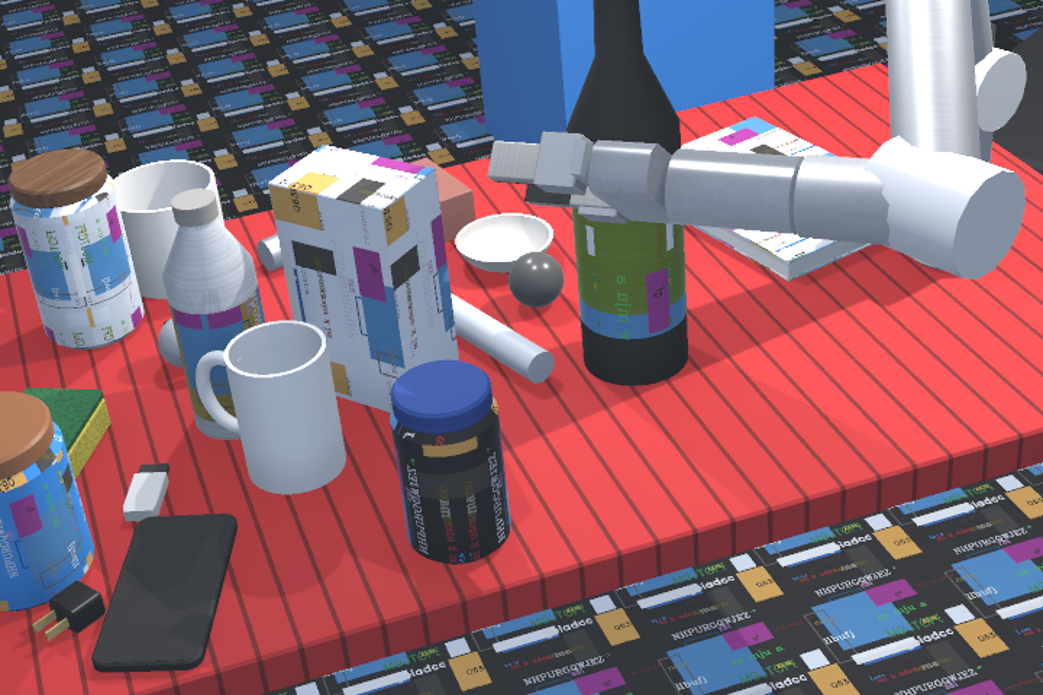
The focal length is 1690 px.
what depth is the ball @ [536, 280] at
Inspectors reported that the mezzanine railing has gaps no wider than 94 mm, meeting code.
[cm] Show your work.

True size ≈ 4.1 cm
Edges: (509, 279), (562, 279)
Apparent size = 562 - 509 = 53 px
Distance from the camera = focal length * true size / apparent size = 1690 * 4.1 / 53 = 130.7 cm
